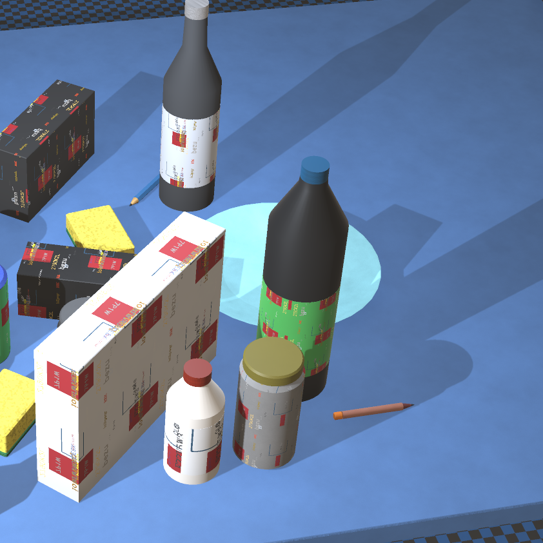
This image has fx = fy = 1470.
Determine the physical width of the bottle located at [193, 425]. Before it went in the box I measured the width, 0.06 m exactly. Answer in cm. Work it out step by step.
Real size ≈ 6.0 cm (given)
So the width is 6.0 cm.
